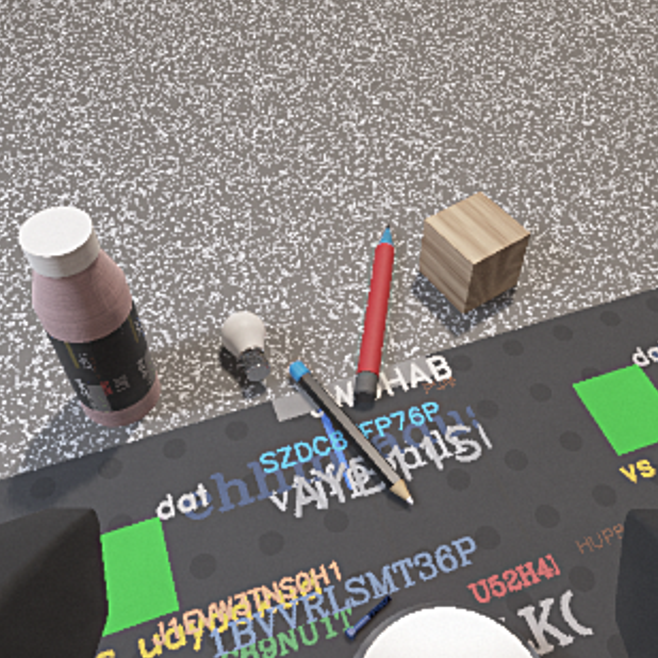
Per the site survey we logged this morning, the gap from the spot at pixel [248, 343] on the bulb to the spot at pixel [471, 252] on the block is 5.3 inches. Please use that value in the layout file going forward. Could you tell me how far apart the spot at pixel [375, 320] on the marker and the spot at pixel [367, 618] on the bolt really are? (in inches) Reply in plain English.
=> Straight line: 6.4 inches.
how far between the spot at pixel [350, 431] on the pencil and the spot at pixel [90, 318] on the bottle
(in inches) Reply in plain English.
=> Straight line: 5.5 inches.
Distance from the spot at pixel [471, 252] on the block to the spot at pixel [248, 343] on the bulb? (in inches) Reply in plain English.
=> It's 5.3 inches, as stated.
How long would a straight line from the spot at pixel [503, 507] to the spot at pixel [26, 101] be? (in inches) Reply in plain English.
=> 18.4 inches
